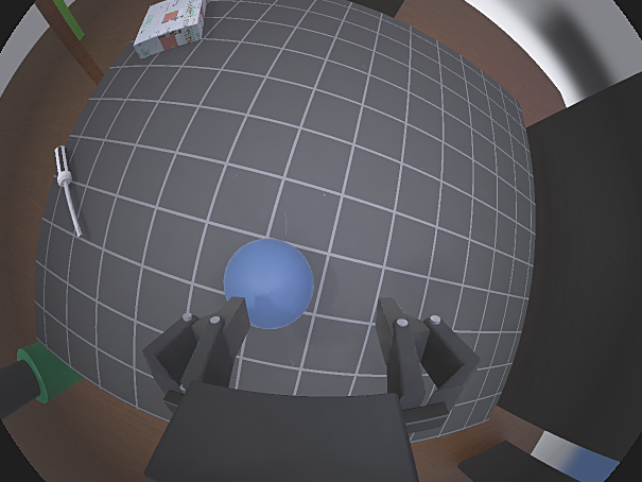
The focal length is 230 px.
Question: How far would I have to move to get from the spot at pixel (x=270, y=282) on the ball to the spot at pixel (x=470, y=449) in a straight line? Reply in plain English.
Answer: The Euclidean distance from the spot at pixel (x=270, y=282) on the ball to the spot at pixel (x=470, y=449) measures 2485 mm.

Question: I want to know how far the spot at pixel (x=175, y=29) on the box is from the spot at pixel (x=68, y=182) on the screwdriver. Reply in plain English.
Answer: As the crow flies, the spot at pixel (x=175, y=29) on the box to the spot at pixel (x=68, y=182) on the screwdriver is 225 mm.

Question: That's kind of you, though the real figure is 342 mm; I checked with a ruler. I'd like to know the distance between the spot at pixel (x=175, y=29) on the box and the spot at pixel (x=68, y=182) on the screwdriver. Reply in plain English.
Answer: Between the spot at pixel (x=175, y=29) on the box and the spot at pixel (x=68, y=182) on the screwdriver, the distance is 342 mm.

